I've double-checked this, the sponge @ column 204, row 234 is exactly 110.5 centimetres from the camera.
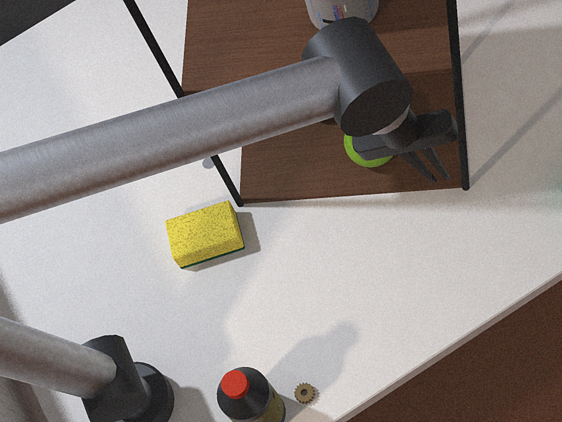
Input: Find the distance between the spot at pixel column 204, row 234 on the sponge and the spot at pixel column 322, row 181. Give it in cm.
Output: 15.2 centimeters
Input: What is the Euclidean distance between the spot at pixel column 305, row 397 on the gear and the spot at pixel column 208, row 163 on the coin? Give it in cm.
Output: 32.2 centimeters
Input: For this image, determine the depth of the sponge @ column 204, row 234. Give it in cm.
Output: 110.5 centimeters
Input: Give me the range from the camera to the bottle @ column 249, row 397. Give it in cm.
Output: 94 centimeters
